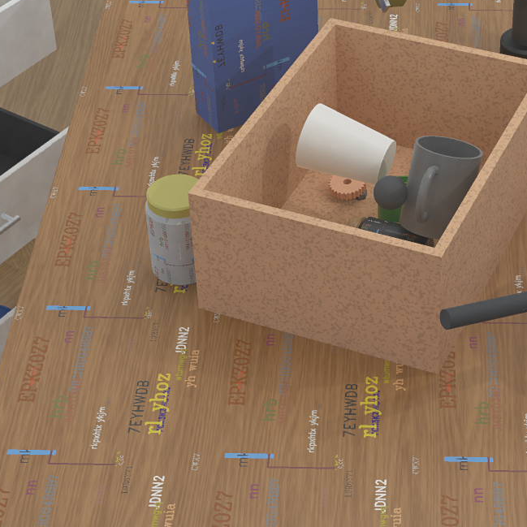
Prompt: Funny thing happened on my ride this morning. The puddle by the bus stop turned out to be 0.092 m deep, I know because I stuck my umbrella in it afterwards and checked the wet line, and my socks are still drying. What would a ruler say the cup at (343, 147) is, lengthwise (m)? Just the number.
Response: 0.12

